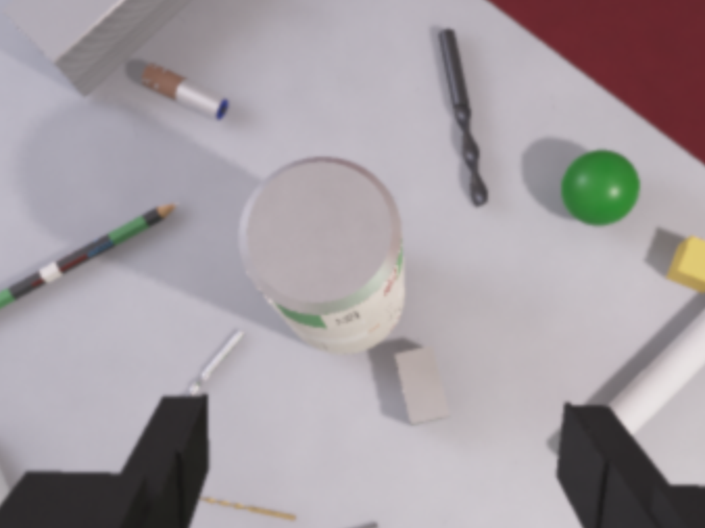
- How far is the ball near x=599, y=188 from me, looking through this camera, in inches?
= 15.8
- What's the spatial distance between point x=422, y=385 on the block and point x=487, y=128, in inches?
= 6
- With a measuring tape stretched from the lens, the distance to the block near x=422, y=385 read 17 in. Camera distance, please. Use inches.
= 17
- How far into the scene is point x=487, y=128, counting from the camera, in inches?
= 19.2
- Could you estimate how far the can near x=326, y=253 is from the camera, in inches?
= 13.3
